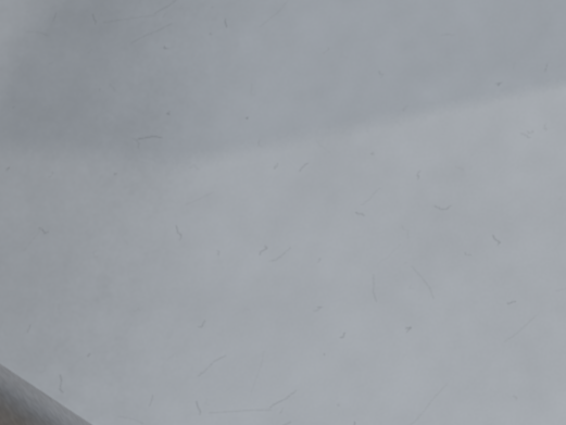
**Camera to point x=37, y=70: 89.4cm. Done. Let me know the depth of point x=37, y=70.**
89.4cm

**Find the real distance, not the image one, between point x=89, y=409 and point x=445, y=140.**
Around 12.9cm

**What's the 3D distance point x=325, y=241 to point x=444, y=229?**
Around 3.8cm

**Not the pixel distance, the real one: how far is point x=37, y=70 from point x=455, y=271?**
Around 19.1cm

